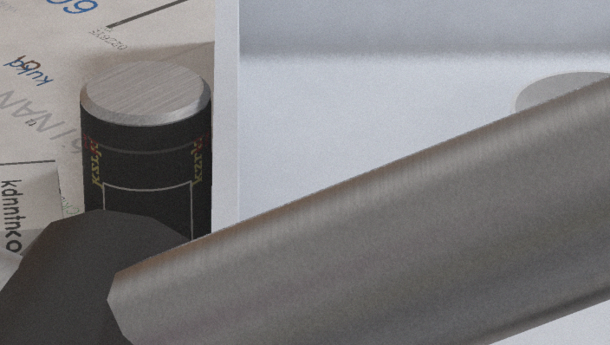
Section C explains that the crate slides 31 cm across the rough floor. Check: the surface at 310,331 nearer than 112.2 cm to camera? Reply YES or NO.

YES.

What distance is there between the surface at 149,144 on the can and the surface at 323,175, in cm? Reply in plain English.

That's roughly 18.3 cm.

